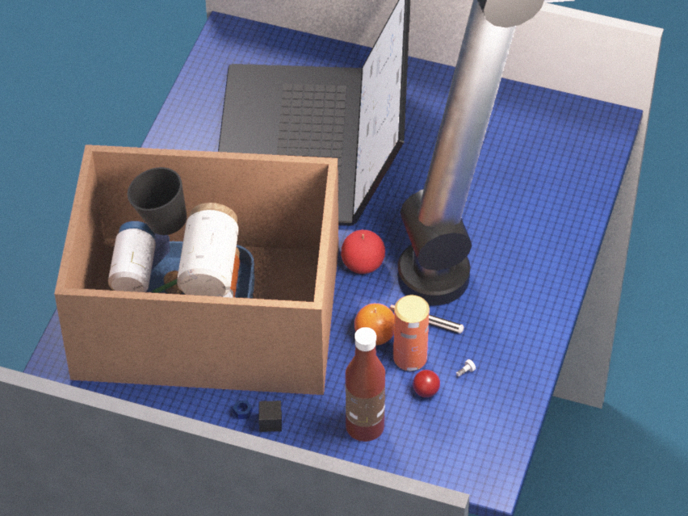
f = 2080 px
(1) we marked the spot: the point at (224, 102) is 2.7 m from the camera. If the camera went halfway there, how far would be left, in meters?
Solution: 1.35 m
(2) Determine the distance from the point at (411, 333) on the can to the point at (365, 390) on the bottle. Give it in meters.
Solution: 0.11 m
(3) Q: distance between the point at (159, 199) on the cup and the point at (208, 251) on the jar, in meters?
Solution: 0.14 m
